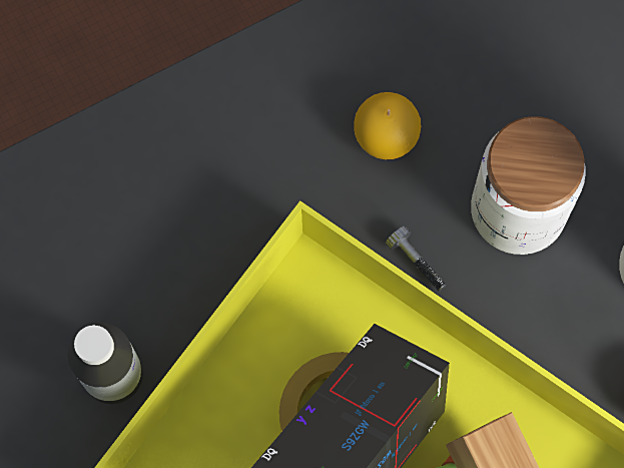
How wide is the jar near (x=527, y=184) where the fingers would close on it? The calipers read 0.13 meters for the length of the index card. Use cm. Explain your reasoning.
Distance ≈ 133.7 cm
Edge pixels: (480, 169), (575, 201)
Size in the image = √((575 - 480)² + (201 - 169)²) = 100 px
Focal length ≈ 1560 px
True size = distance × size in the image / focal length = 133.7 × 100 / 1560 = 8.6 cm
